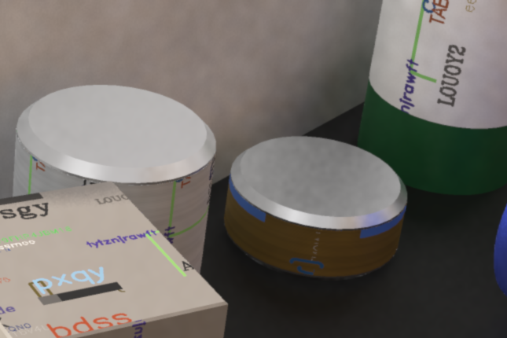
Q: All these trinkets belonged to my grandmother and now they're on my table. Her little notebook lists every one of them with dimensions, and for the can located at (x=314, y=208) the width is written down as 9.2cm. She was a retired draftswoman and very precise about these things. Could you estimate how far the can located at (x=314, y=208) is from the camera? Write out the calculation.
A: Physical size = 9.2 cm, as given
Opposite edges: (227, 192), (402, 224)
Size in pixels = sqrt((402 - 227)**2 + (224 - 192)**2) = 178 px
Focal length ~ 1570 px
Distance from the camera = focal length * physical size / size in pixels = 1570 * 9.2 / 178 = 81.1 cm
